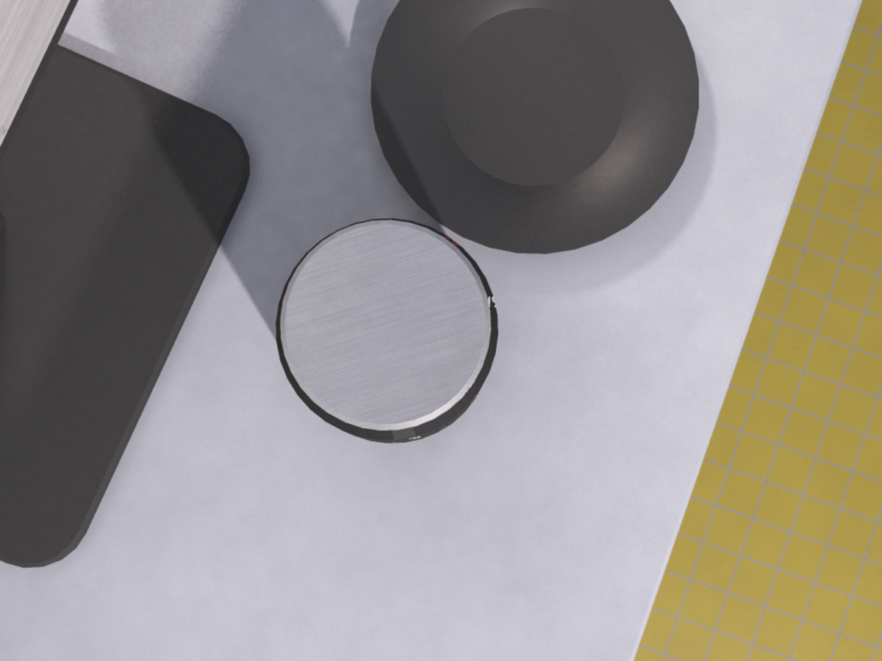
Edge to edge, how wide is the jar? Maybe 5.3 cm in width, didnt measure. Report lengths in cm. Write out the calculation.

Distance ≈ 63.9 cm
Edges: (288, 279), (486, 378)
Span in pixels = √((486 − 288)² + (378 − 279)²) = 221 px
Focal length ≈ 1650 px
True span = distance × span in pixels / focal length = 63.9 × 221 / 1650 = 8.6 cm
